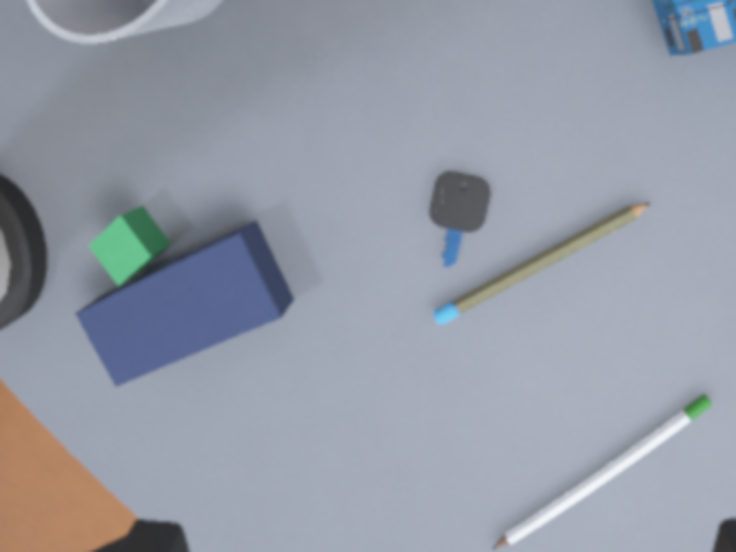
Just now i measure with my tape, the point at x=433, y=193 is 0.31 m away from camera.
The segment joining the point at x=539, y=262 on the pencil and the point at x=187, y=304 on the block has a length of 0.171 m.
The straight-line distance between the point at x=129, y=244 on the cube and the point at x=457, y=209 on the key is 0.161 m.
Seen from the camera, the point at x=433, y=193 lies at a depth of 0.31 m.
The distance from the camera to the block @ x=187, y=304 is 0.315 m.
